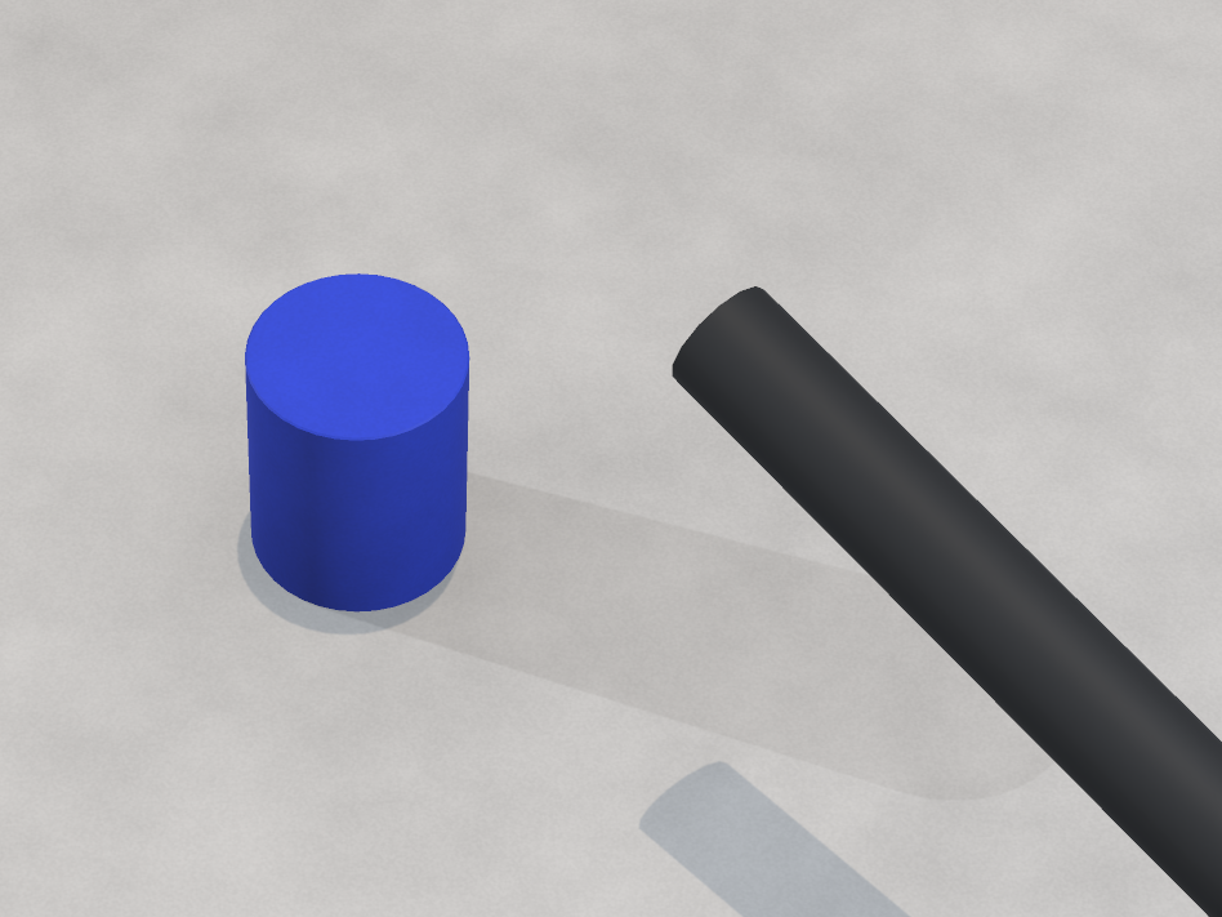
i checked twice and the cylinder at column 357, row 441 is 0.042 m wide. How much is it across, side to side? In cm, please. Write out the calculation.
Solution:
Actual size ≈ 4.2 cm (given)
So the width is 4.2 cm.
